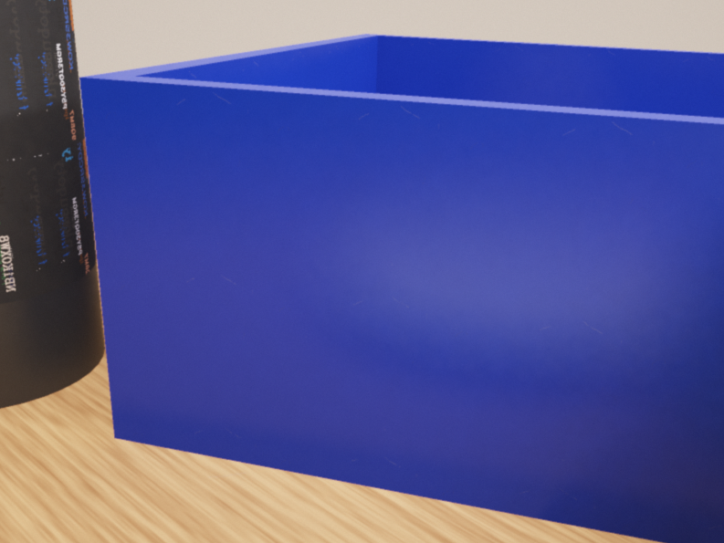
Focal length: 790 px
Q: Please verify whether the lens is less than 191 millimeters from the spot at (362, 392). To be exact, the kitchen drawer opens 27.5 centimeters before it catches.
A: No
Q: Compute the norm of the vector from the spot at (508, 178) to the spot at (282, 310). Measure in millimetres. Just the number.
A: 78
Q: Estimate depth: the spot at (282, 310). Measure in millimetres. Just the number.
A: 235
